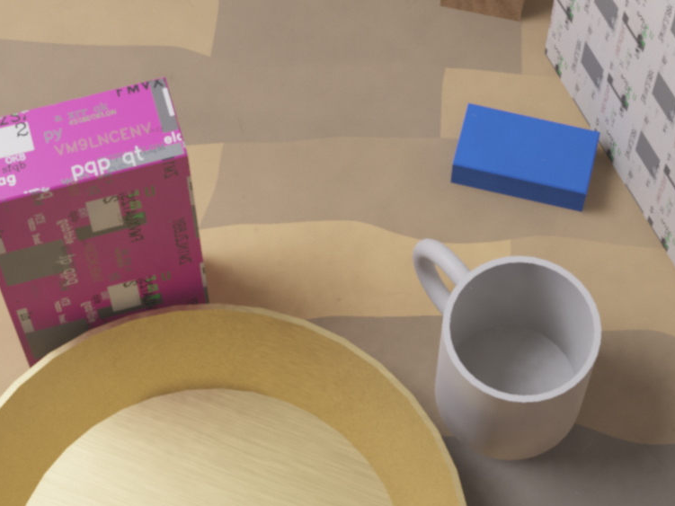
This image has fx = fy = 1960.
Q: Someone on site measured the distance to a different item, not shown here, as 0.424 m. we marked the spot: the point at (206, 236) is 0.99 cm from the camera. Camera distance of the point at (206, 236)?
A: 0.99 cm can't be right. It looks like about 0.988 m.
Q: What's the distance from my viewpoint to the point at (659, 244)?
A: roughly 0.986 m
